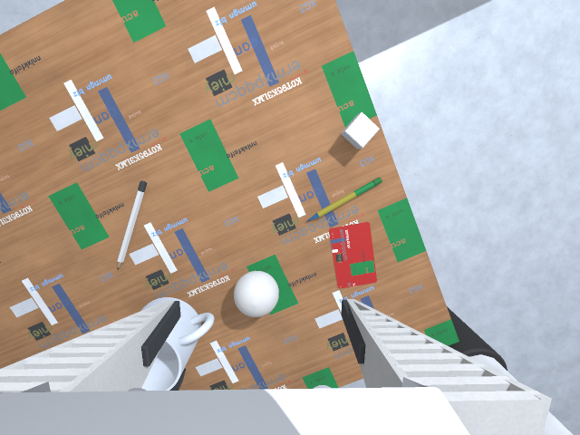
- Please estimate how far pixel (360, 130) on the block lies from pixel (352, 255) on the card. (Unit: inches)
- 6.3 in
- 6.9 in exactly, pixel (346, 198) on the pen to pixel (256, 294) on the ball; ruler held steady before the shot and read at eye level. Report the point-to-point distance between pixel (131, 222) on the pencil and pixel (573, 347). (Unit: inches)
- 69.2 in
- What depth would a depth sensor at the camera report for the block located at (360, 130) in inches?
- 13.9 in
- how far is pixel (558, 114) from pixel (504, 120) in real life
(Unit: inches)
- 7.8 in
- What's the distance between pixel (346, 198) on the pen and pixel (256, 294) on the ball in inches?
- 6.9 in
